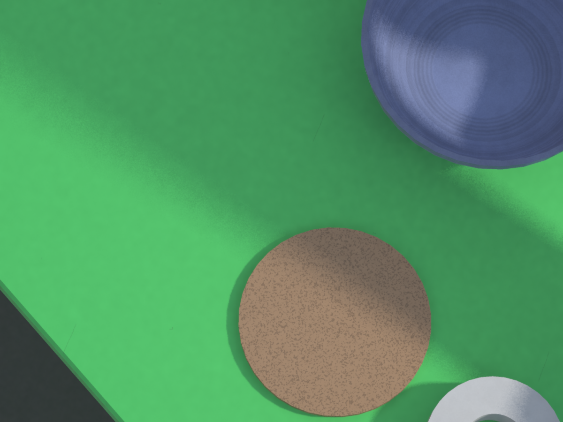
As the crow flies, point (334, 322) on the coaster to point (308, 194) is 7.1 centimetres.
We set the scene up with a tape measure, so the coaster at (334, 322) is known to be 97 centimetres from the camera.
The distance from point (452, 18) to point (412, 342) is 19 centimetres.
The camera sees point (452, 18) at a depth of 101.9 centimetres.
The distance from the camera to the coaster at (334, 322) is 97 centimetres.
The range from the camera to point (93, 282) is 97.8 centimetres.
